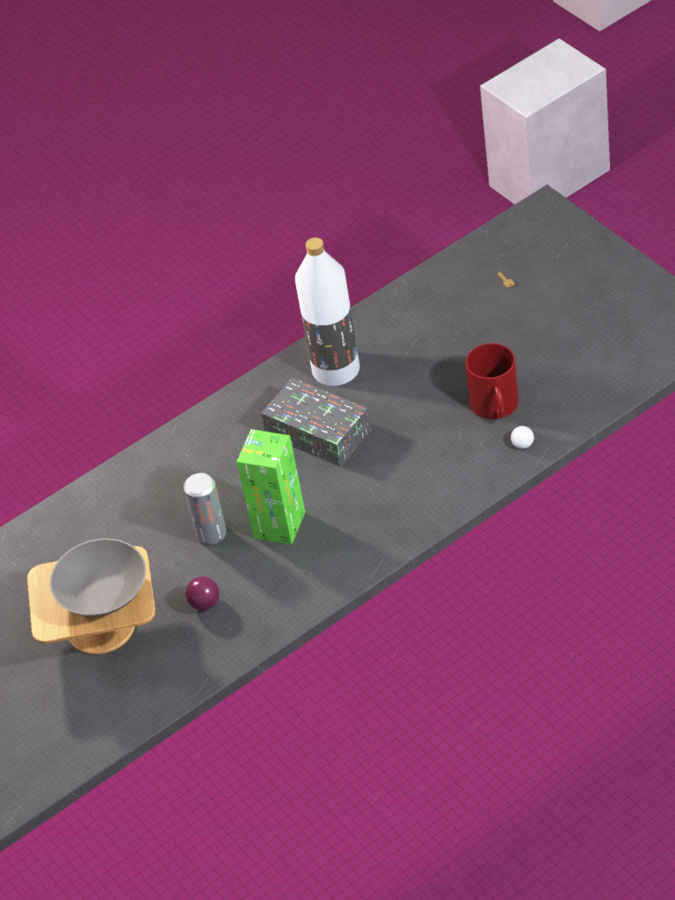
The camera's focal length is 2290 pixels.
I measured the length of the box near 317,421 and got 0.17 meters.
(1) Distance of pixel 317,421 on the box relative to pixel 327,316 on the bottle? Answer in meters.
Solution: Straight line: 0.18 meters.
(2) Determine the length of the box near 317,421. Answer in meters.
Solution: The stated value is 0.17 meters.
